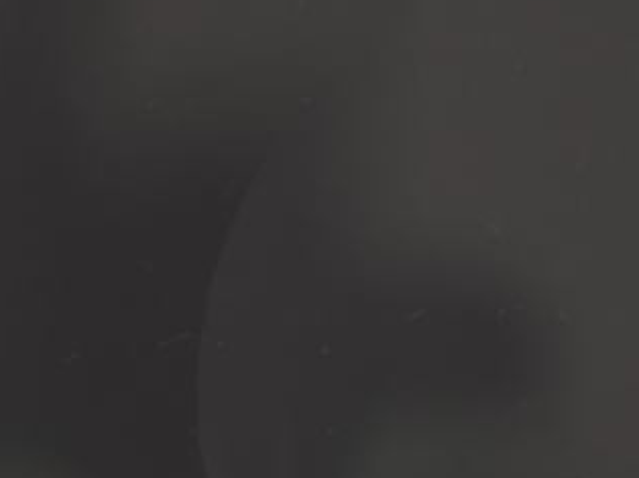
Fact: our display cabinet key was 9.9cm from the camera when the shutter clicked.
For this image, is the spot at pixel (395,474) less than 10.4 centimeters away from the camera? no
